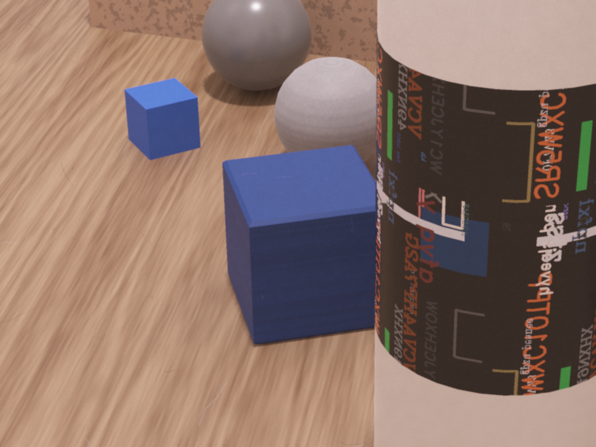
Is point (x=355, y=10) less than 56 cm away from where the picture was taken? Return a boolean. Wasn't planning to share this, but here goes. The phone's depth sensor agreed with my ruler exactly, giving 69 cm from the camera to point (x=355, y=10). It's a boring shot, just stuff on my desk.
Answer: False.
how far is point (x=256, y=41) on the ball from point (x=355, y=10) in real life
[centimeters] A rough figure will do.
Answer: 7
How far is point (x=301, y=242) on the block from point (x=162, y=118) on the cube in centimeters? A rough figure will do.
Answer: 15
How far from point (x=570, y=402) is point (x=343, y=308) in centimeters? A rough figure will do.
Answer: 12
